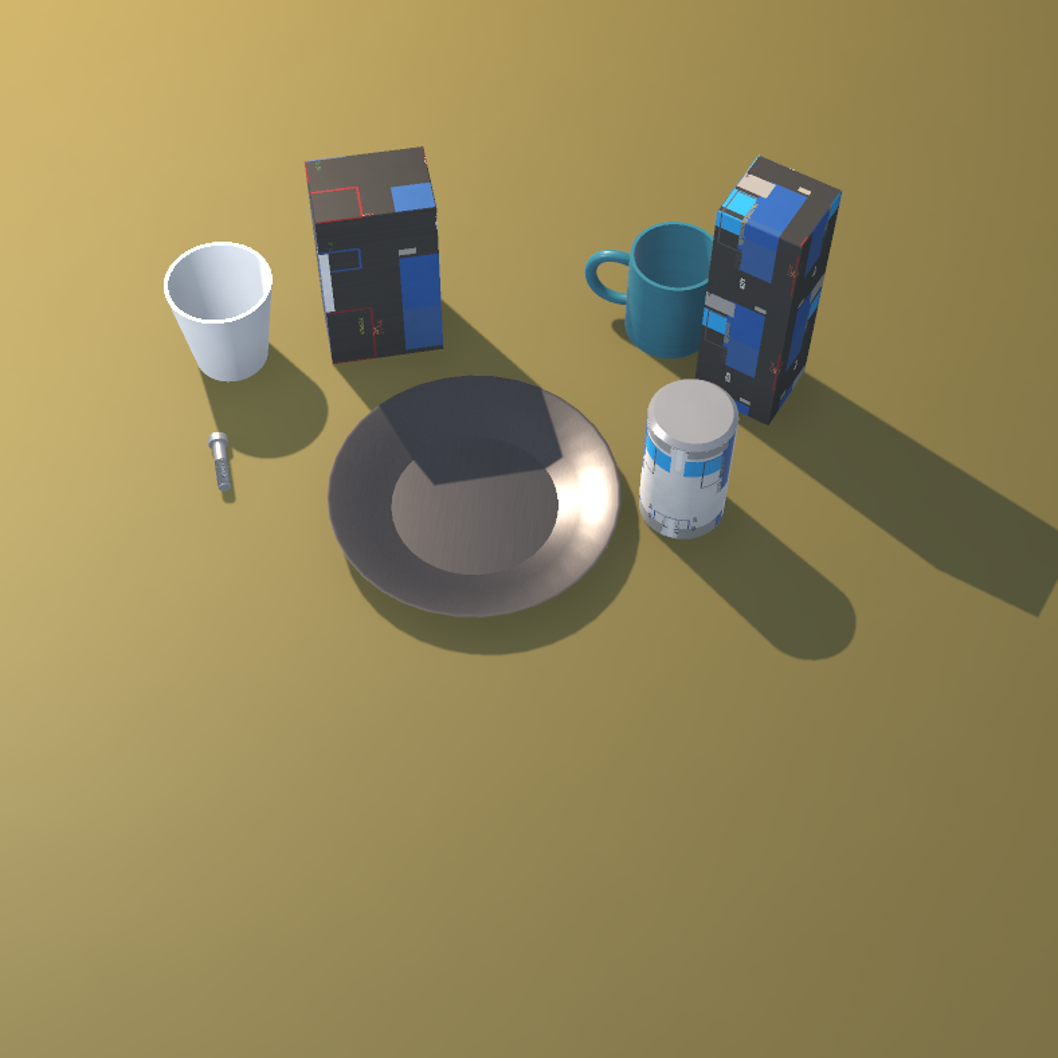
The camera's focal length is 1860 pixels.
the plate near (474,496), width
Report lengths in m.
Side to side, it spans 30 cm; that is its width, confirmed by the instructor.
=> 0.3 m.
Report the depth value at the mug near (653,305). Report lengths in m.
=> 1.98 m.
